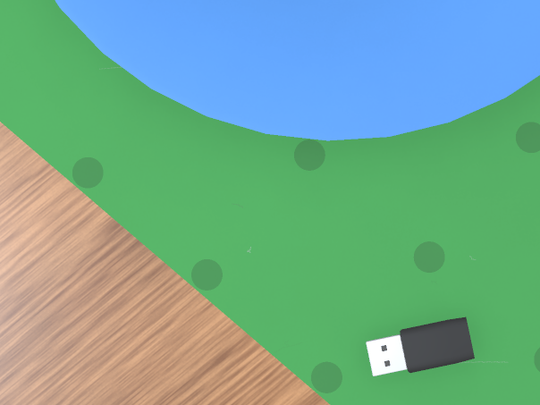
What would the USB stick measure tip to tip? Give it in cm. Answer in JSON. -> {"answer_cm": 3.5}
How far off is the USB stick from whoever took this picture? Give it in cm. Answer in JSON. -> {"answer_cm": 42.7}
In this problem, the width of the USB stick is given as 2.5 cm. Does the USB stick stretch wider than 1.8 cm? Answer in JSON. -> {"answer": true}
